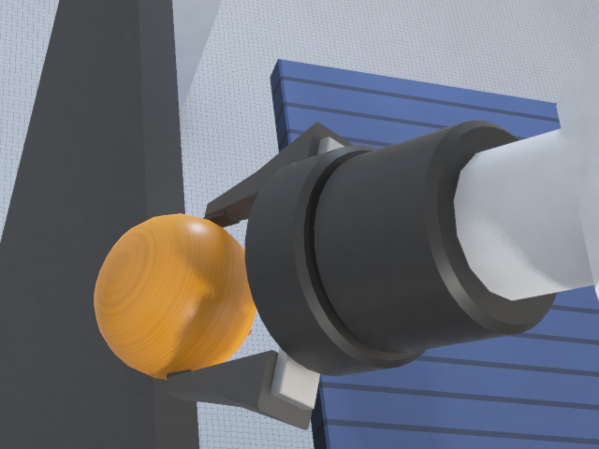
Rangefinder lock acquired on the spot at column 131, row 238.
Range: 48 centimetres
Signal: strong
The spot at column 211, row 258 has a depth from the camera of 47 centimetres.
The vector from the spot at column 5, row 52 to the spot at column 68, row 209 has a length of 109.1 centimetres.
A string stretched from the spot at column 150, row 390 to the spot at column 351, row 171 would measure 16.5 centimetres.
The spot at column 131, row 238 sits 48 centimetres from the camera.
